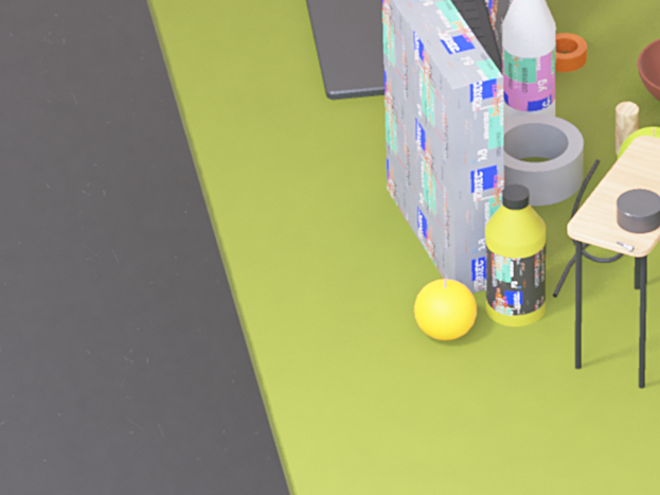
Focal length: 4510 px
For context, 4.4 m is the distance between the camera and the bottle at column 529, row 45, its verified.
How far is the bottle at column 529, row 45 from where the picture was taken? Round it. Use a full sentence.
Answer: The camera depth at the bottle at column 529, row 45 is 4.4 m.
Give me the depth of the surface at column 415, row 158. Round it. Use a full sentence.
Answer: Seen from the camera, the surface at column 415, row 158 lies at a depth of 4.3 m.
